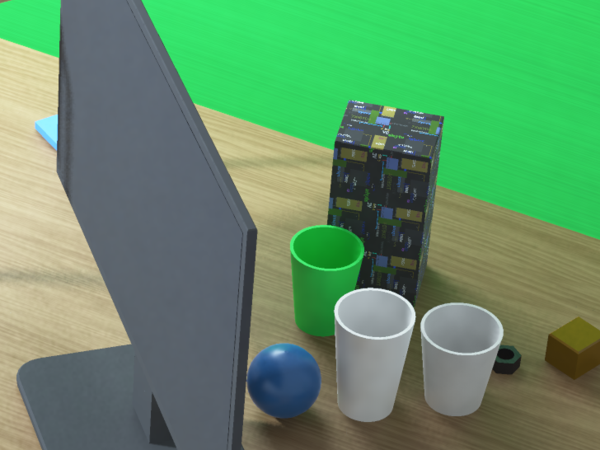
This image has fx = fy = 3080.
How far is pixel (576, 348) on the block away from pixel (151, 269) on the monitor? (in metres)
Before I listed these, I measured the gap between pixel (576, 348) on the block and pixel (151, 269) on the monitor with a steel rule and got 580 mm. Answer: 0.58 metres
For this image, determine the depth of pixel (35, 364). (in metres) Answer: 3.54 metres
